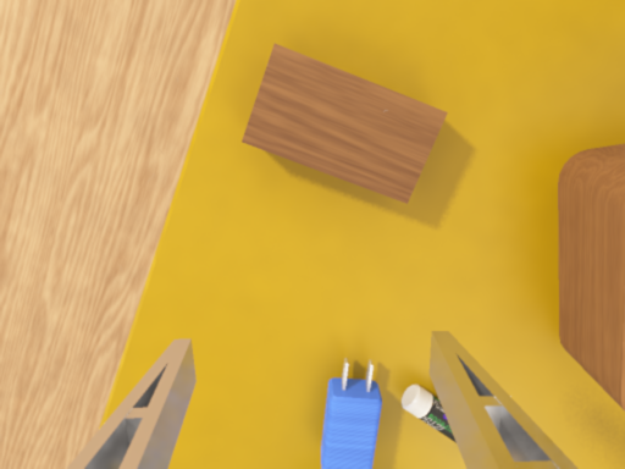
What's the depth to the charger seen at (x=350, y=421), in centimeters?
The distance between the lens and the charger seen at (x=350, y=421) is 26 centimetres.
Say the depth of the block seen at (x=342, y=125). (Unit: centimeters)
The camera depth at the block seen at (x=342, y=125) is 21 centimetres.
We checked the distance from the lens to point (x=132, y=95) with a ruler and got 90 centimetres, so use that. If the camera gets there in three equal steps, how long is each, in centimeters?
That would be 30 centimetres.
